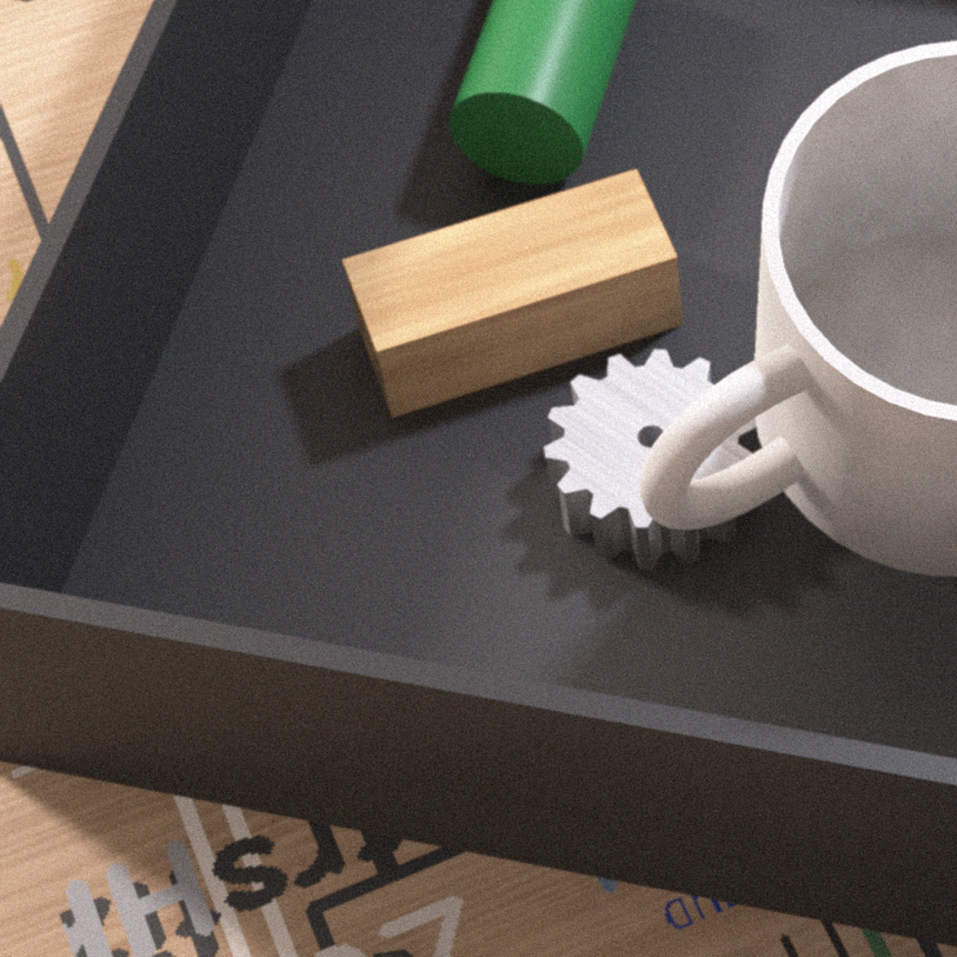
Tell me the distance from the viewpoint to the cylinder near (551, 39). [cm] about 70.7 cm
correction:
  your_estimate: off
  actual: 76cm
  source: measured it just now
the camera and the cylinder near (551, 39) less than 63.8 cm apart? no
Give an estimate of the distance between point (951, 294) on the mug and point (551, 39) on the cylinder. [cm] about 15.2 cm
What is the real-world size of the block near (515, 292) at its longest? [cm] about 8.3 cm
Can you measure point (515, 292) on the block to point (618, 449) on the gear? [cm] about 5.2 cm
